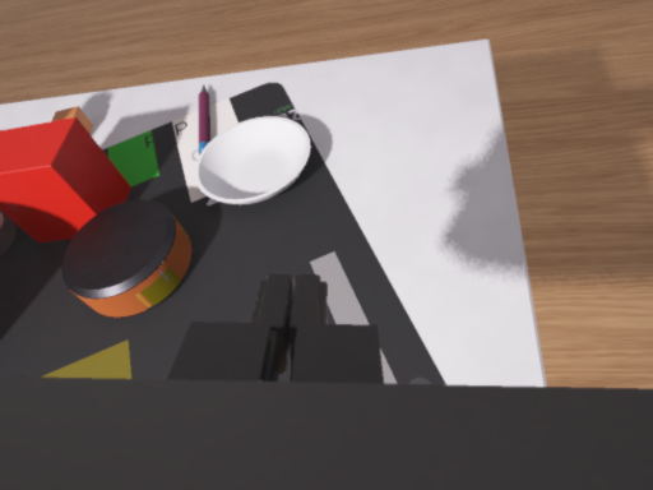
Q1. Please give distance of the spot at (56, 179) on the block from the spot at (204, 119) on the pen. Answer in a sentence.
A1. The distance from the spot at (56, 179) on the block to the spot at (204, 119) on the pen is 146 mm.

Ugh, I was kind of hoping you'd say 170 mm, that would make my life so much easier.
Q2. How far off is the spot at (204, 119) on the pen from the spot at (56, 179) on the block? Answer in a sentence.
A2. As the crow flies, the spot at (56, 179) on the block to the spot at (204, 119) on the pen is 146 mm.

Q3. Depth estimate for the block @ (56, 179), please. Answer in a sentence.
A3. The range from the camera to the block @ (56, 179) is 336 mm.

